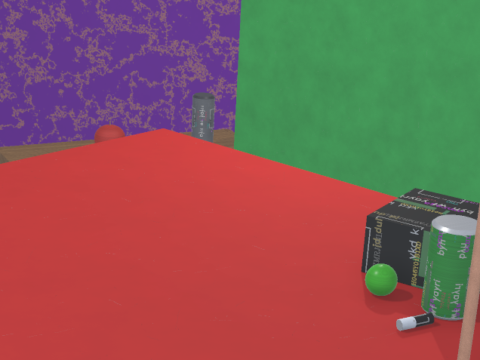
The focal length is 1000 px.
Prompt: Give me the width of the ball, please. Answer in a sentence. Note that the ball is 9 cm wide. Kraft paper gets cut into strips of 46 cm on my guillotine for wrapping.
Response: For the ball, the width is 9 cm.

